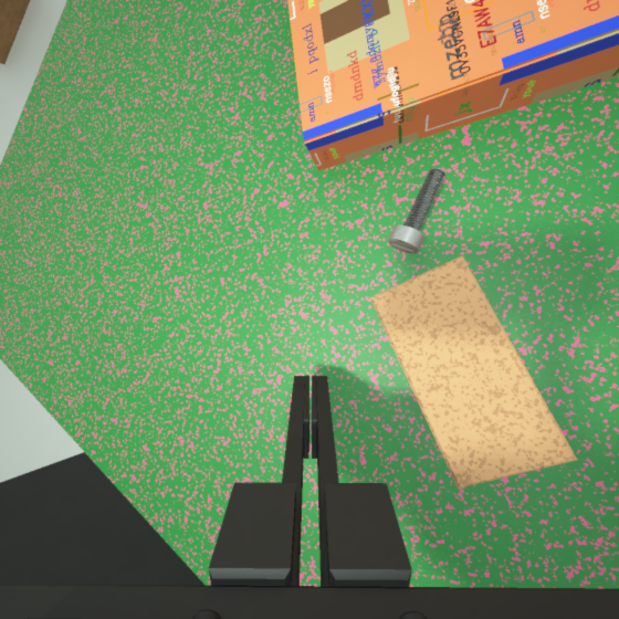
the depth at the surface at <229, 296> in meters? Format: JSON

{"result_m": 0.167}

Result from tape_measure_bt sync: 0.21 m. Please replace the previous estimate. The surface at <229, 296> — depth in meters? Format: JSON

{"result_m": 0.21}

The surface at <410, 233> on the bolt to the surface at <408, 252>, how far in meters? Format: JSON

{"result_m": 0.016}

